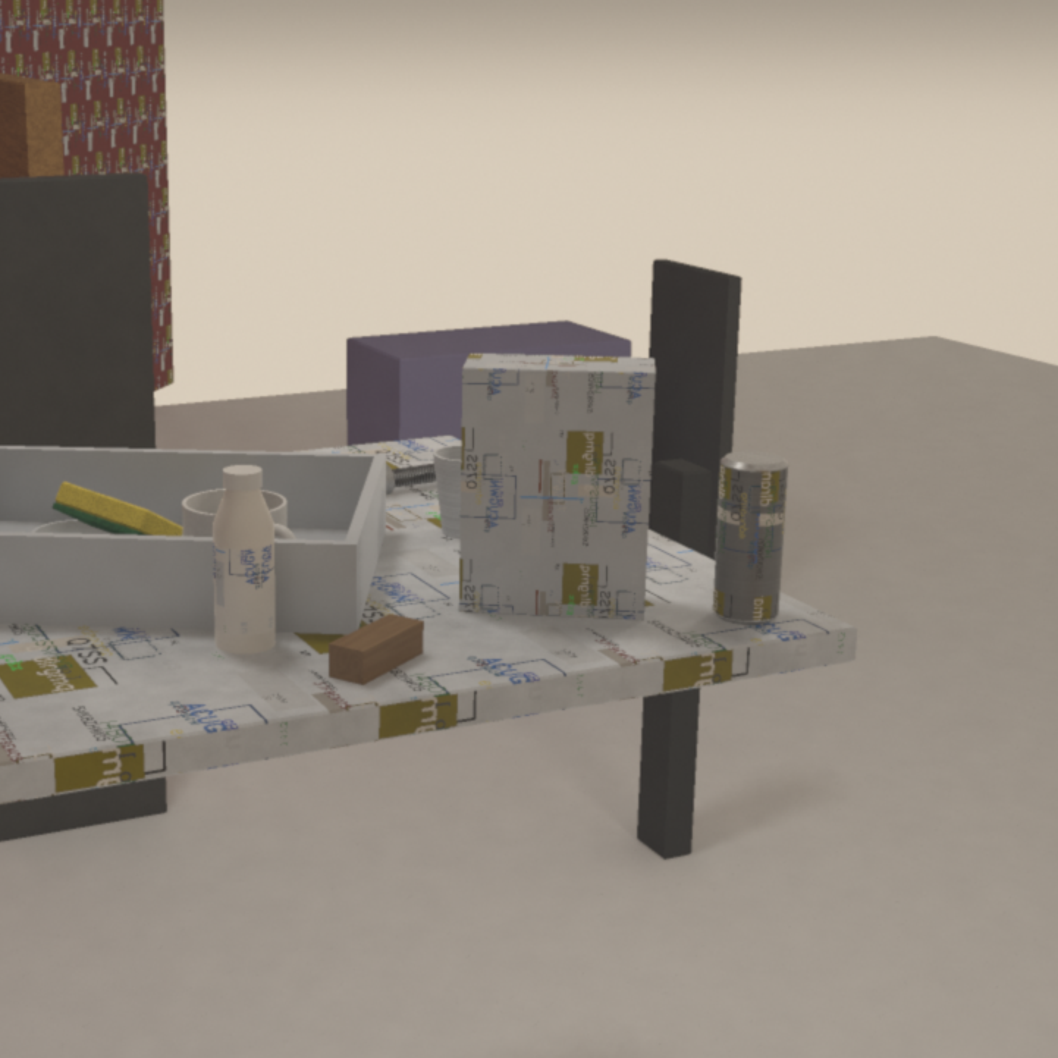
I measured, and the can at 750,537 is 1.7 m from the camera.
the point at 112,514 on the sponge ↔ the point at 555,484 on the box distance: 0.4 m
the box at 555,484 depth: 1.7 m
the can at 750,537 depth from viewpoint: 1.7 m
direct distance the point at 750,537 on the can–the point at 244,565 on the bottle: 0.5 m
